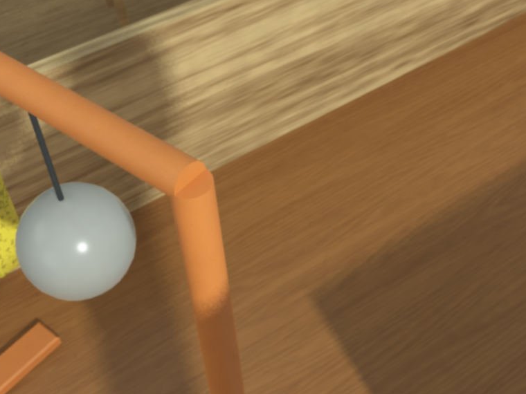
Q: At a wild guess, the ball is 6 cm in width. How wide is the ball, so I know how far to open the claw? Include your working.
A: Distance from the camera ~ 27.0 cm
Edges: (33, 284), (118, 198)
Apparent span = sqrt((118 - 33)**2 + (284 - 198)**2) = 121 px
Focal length ~ 770 px
Physical span = distance from the camera * apparent span / focal length = 27.0 * 121 / 770 = 4.2 cm
